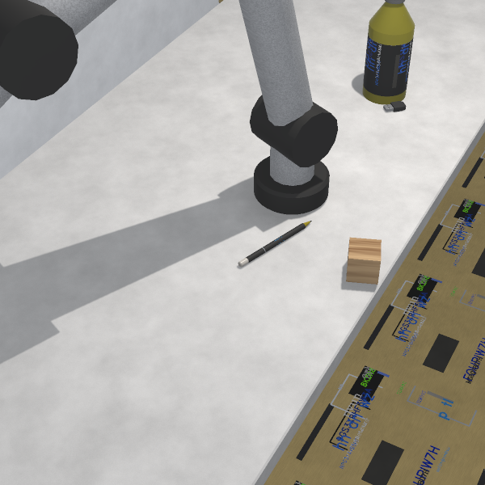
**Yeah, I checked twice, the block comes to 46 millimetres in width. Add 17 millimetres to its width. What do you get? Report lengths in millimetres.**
63 millimetres.

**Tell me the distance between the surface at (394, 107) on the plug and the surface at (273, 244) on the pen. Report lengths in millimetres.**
Around 441 millimetres.

